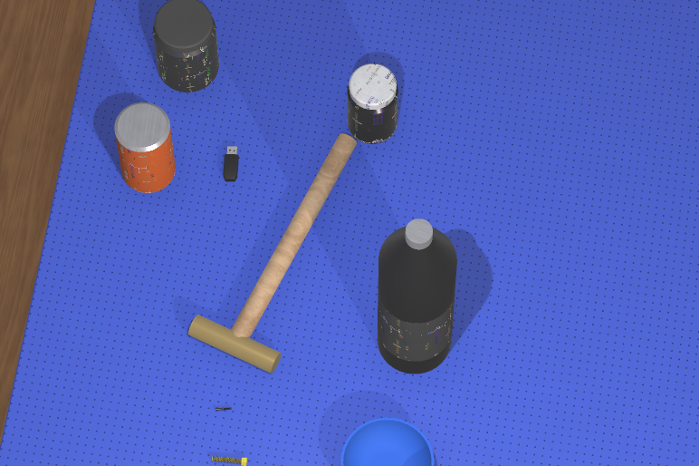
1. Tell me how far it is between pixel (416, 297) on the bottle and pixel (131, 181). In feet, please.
1.5 feet.
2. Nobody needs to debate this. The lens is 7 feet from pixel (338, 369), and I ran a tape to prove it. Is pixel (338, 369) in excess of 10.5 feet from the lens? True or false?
False.
